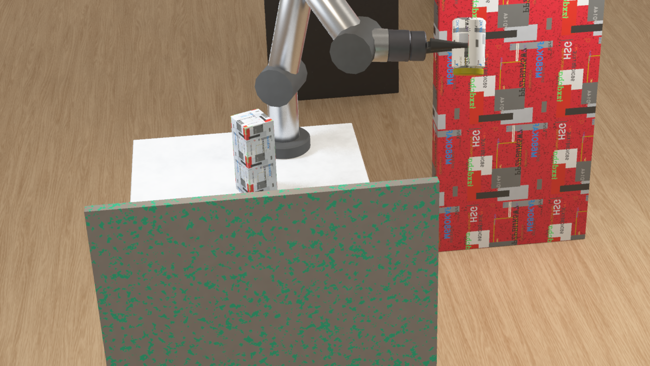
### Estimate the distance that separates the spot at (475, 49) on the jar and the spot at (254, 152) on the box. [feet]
Roughly 1.9 ft in a straight line.

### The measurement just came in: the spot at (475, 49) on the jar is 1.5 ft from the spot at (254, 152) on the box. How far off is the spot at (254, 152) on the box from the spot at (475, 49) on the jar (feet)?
According to the information above, 1.5 ft.

